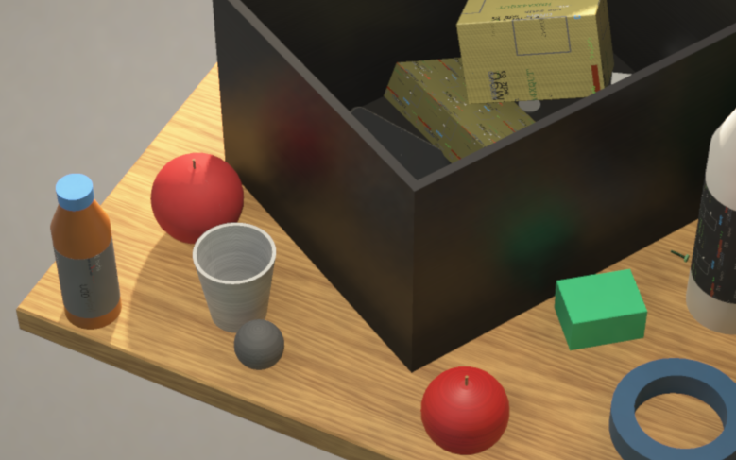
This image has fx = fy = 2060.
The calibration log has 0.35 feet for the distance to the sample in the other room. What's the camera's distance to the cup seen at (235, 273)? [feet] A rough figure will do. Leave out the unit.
6
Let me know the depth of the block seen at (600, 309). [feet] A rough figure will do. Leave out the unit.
6
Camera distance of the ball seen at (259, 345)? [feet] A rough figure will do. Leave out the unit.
6
